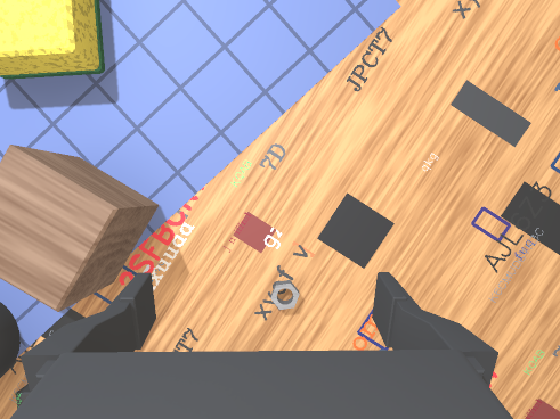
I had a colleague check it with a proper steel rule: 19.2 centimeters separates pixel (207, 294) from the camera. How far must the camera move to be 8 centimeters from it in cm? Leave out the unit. 11.2
